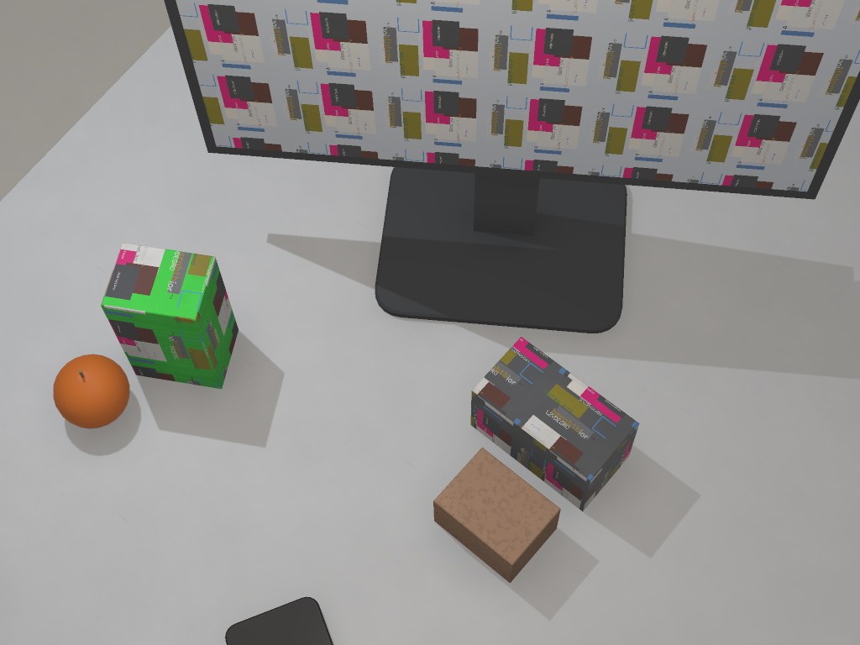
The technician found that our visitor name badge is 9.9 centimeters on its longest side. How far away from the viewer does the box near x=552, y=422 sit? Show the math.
Physical span ≈ 13.1 cm
Opposite edges: (488, 372), (616, 471)
Apparent span = √((616 − 488)² + (471 − 372)²) = 162 px
Focal length ≈ 1310 px
Depth = focal length × physical span / apparent span = 1310 × 13.1 / 162 = 105.9 cm
